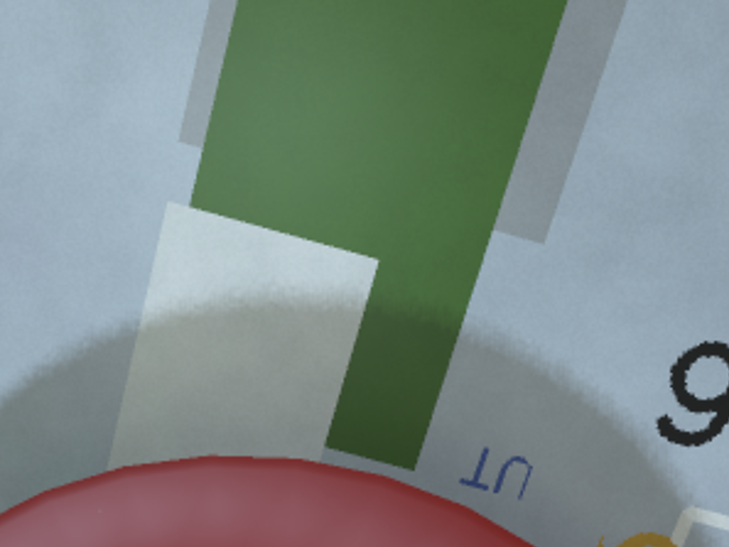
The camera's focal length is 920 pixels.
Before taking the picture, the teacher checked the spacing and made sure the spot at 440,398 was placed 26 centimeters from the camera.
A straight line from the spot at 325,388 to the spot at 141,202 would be 7.2 centimeters long.
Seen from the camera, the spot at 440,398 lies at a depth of 26 centimeters.
